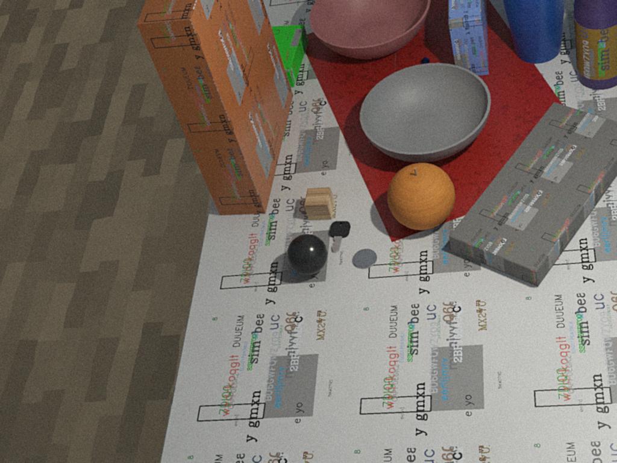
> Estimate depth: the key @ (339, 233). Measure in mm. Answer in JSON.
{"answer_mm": 1136}
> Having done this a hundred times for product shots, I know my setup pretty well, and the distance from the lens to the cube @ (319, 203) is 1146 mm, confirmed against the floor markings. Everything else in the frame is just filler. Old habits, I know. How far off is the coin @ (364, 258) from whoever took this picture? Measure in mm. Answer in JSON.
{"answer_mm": 1112}
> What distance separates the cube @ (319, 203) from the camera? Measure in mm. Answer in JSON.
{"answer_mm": 1146}
